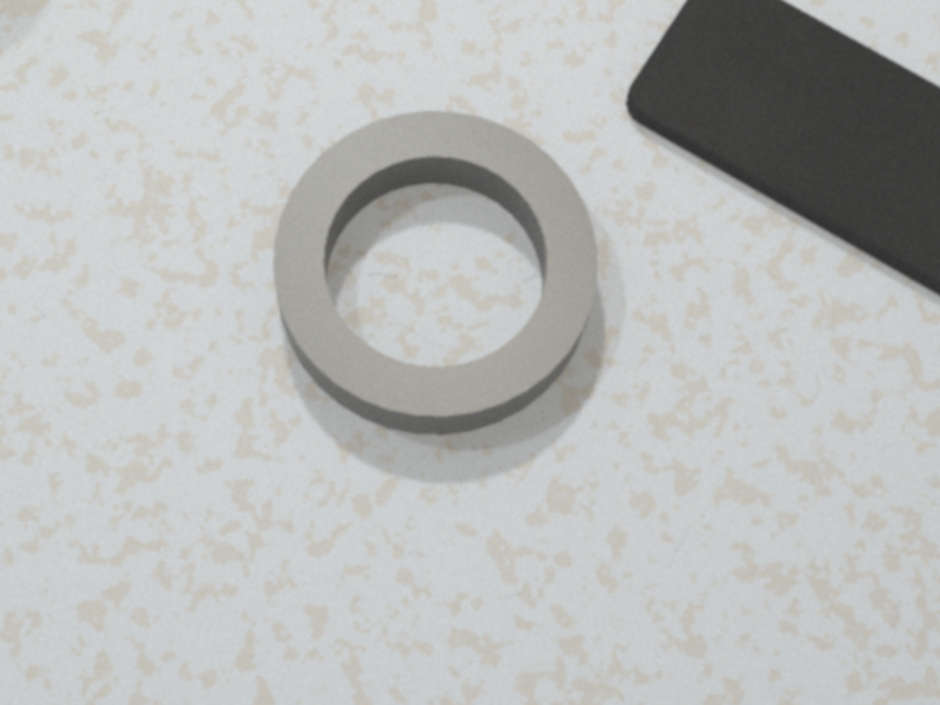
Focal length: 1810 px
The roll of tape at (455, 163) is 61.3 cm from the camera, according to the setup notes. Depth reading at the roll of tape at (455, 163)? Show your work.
Distance ≈ 61.3 cm (as stated)
So the depth is 61.3 cm.
